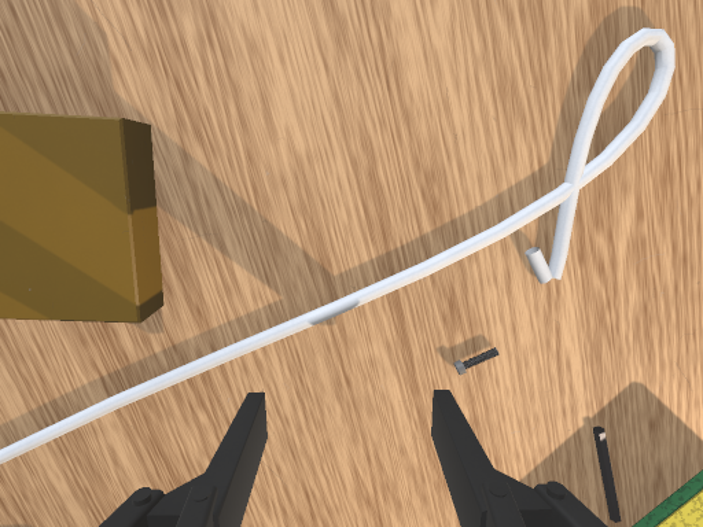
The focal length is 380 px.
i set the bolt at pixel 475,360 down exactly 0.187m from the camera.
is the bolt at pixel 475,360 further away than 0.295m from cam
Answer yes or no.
No.
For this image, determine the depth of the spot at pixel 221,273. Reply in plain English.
The range from the camera to the spot at pixel 221,273 is 0.177m.
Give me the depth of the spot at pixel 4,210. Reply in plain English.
The camera is separated from the spot at pixel 4,210 by 0.145m.
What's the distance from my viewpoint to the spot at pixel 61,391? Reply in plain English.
The camera is separated from the spot at pixel 61,391 by 0.189m.
